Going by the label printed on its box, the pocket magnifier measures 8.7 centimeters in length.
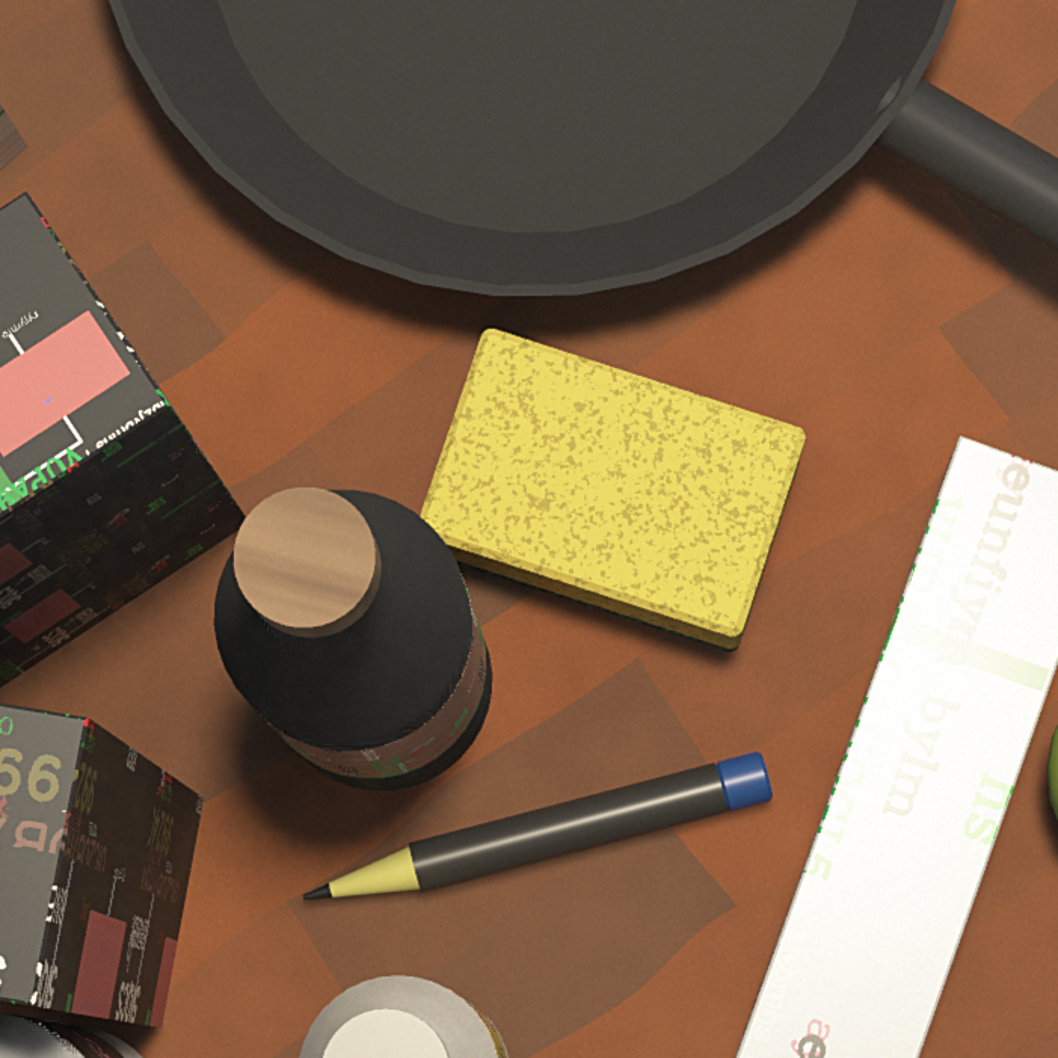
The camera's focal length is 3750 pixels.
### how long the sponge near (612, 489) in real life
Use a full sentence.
The longest visible dimension of the sponge near (612, 489) is 9 centimeters.

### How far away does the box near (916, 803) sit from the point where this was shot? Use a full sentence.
Along the camera's viewing axis, the box near (916, 803) is 97.5 centimeters out.

